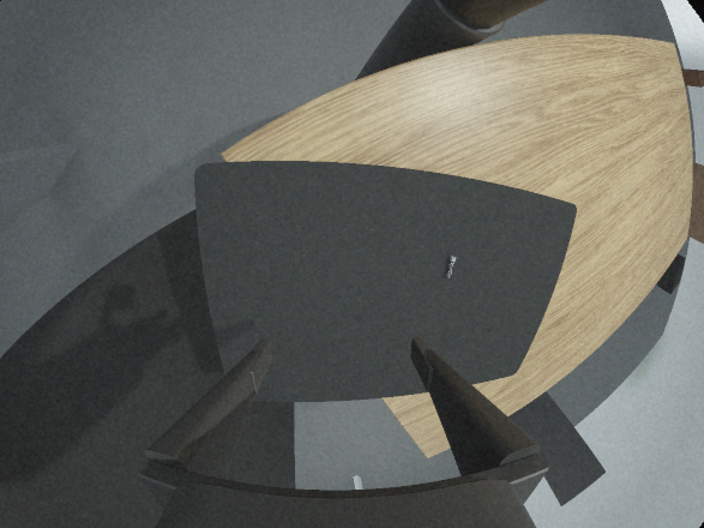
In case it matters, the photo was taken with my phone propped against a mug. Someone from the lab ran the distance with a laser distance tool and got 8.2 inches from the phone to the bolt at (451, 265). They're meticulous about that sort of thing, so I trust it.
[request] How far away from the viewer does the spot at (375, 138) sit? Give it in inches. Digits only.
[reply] 6.6
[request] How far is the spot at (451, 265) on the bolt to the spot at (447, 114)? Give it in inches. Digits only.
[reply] 4.6
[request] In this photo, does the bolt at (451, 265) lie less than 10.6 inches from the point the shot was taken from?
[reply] Yes
